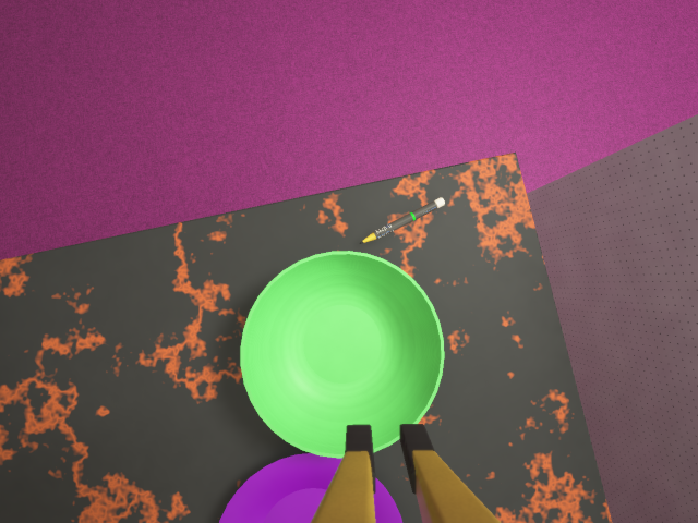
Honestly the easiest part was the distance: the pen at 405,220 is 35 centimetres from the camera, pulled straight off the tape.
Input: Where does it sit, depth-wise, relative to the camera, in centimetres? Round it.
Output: 35
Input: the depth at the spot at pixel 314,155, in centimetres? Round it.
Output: 104
